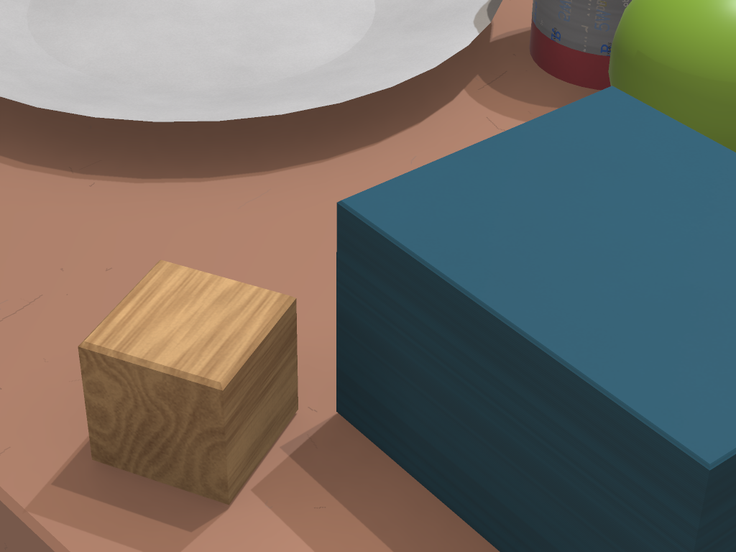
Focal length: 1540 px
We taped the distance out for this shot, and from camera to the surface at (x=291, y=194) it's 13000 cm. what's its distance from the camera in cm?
It looks closer to 53.3 cm, so I'd double-check that 13000 cm.

